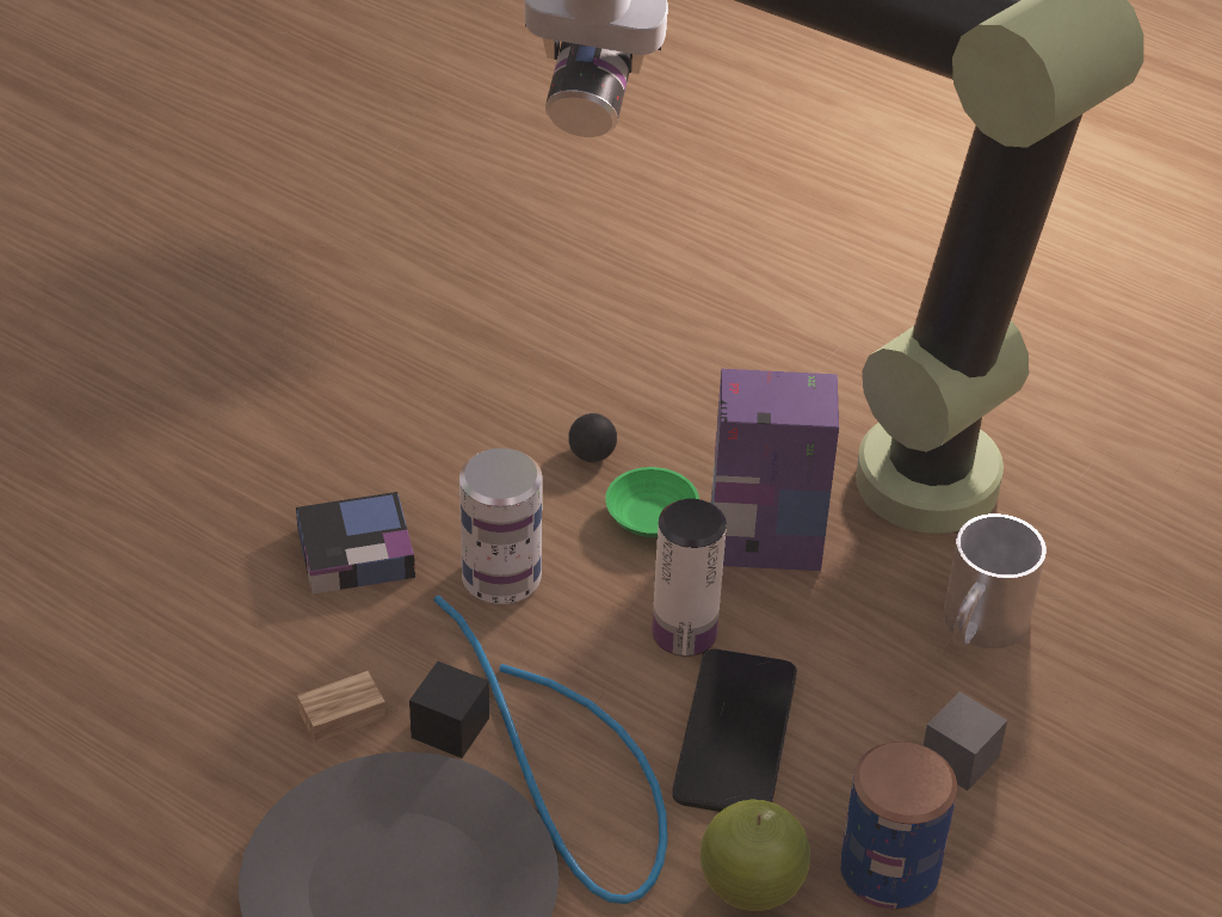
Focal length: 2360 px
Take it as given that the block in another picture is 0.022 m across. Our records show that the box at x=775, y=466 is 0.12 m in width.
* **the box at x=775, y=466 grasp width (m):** 0.12
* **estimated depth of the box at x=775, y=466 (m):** 2.37
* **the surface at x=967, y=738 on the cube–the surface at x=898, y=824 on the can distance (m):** 0.2
